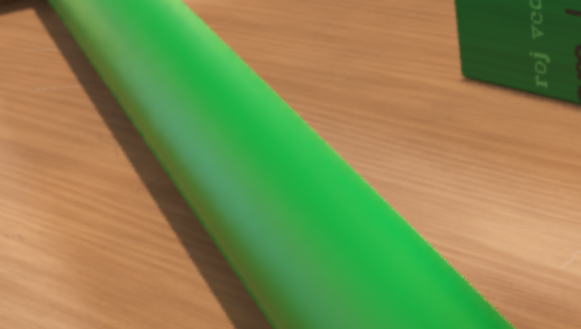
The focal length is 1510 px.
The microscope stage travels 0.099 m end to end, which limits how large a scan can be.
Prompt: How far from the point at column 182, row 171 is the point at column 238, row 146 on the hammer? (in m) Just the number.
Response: 0.019

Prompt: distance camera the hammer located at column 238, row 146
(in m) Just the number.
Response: 0.241

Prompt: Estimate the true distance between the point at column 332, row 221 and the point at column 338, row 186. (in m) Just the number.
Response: 0.012

